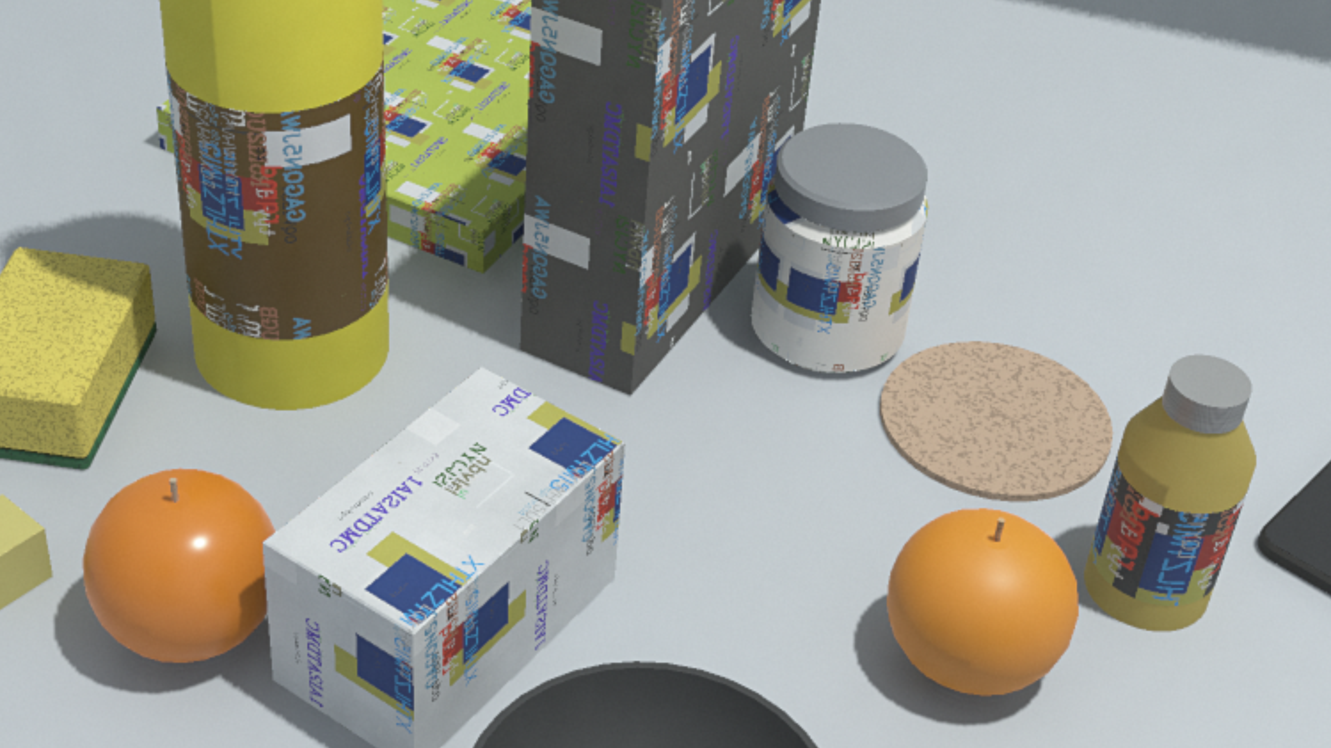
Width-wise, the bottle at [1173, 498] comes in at 4.8 centimeters.
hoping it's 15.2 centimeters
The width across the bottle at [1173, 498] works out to 4.8 centimeters.
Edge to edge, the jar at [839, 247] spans 6.8 centimeters.
